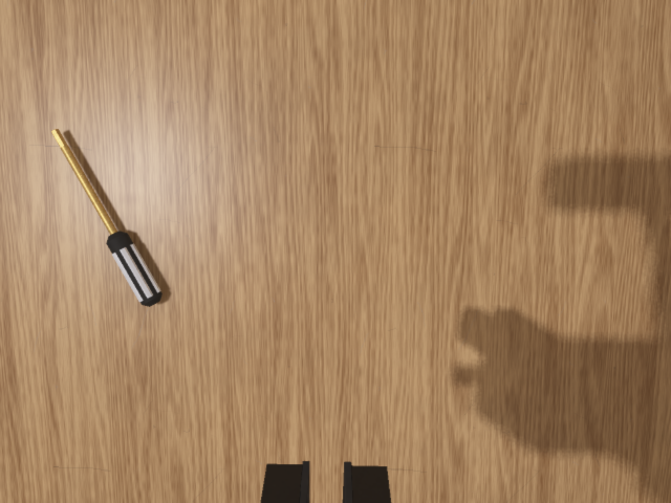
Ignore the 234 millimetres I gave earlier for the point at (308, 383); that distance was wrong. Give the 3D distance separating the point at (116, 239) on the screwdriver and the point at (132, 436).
~123 millimetres
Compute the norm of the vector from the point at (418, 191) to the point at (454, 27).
Approximately 90 millimetres.
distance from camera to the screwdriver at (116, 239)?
284 millimetres, roughly.
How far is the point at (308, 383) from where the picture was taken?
About 309 millimetres.
